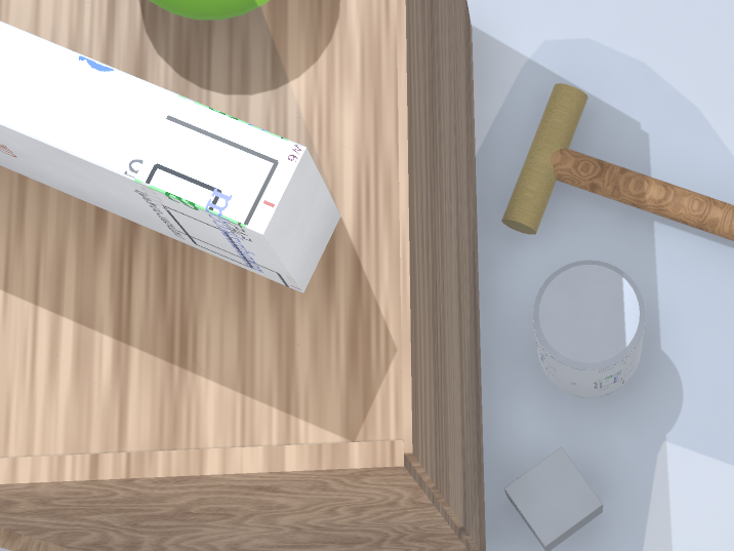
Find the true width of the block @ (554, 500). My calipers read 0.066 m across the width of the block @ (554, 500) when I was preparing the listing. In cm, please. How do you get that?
True size = 6.6 cm (from the question)
There's nothing to calculate: the width is 6.6 cm.
